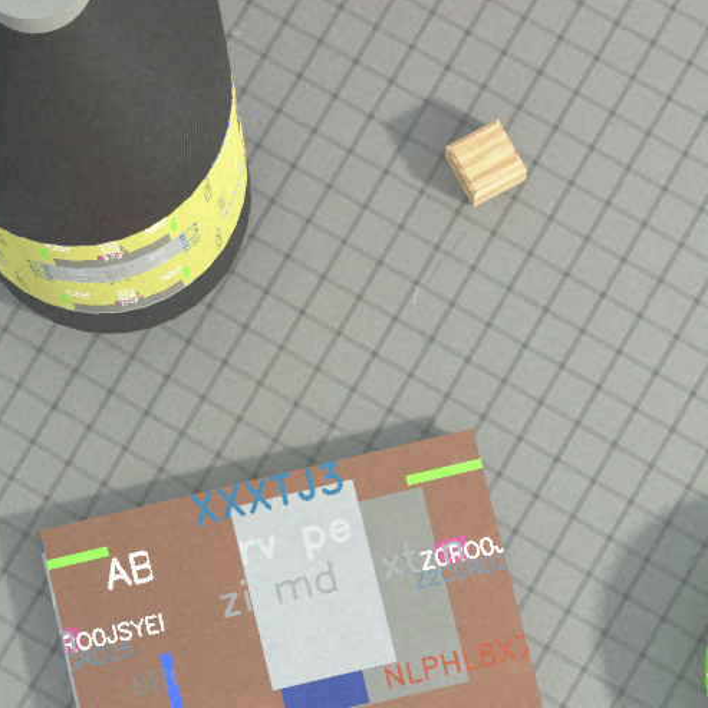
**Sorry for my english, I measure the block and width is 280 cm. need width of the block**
Roughly 1.9 cm. The 280 cm figure must have the wrong number or unit.

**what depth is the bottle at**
about 114.9 cm

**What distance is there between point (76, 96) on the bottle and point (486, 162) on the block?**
about 27.2 cm

